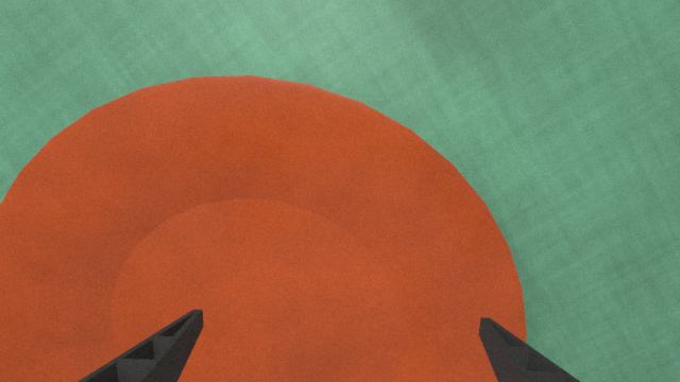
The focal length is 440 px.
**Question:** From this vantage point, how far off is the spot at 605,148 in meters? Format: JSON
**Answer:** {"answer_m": 0.173}

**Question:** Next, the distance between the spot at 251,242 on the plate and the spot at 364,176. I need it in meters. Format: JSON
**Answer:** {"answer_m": 0.057}

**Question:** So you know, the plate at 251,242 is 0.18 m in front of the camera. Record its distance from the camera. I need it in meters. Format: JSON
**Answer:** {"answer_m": 0.18}

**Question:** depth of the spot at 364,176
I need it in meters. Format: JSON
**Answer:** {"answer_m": 0.163}

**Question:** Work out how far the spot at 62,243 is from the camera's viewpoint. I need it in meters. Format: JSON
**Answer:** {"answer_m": 0.175}

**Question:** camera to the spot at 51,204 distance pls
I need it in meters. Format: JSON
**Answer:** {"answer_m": 0.168}

